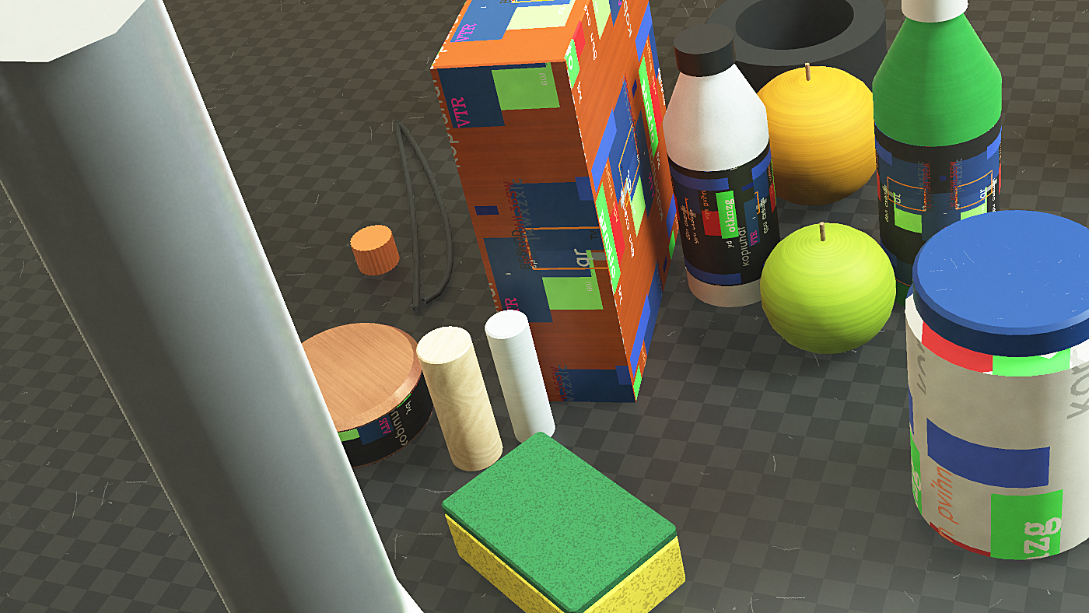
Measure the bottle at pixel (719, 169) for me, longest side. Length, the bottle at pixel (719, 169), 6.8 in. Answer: It's 6.8 in long.
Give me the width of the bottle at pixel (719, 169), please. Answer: 2.3 in wide.
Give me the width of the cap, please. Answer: 1.1 in
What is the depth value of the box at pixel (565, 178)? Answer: 27.8 in.
